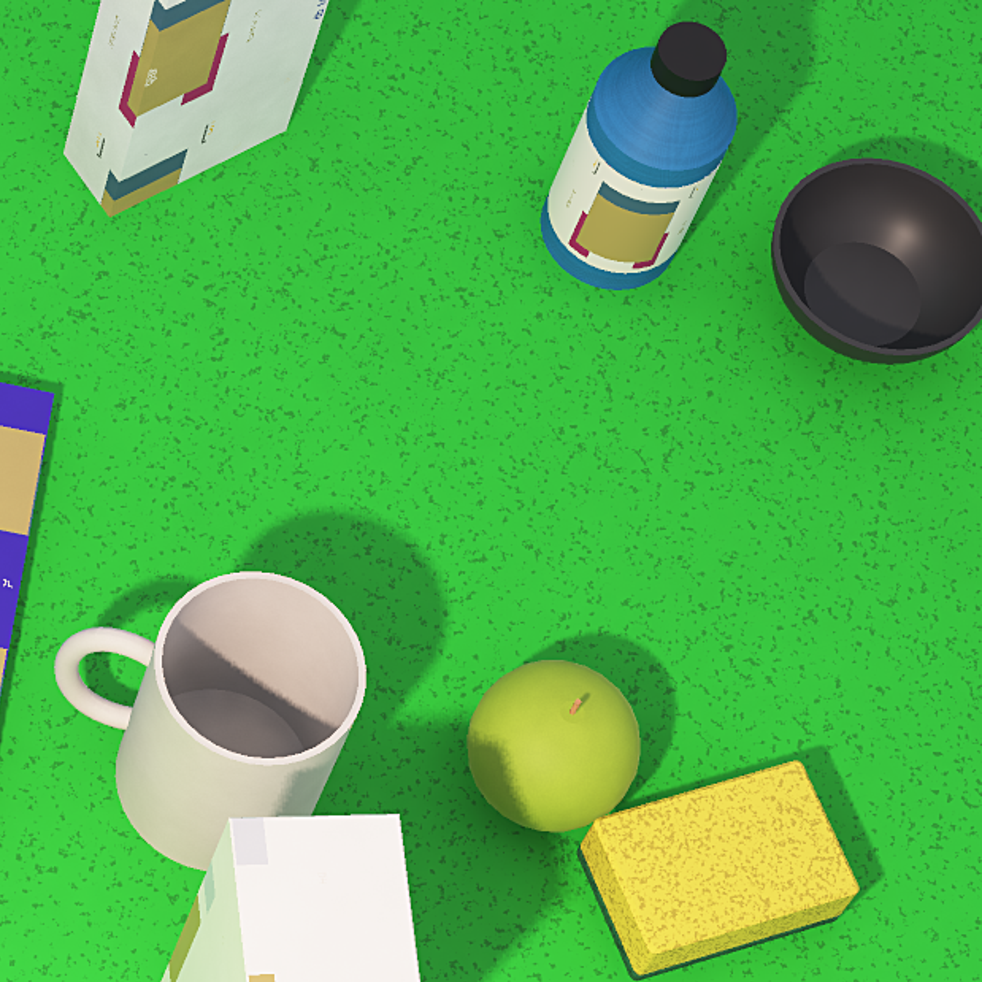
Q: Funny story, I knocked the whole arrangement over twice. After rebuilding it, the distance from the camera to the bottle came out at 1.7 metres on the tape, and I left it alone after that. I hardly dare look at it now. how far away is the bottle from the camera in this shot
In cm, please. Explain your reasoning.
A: Distance = 170.0 cm (your figure)
There's nothing to calculate: the depth is 170.0 cm.
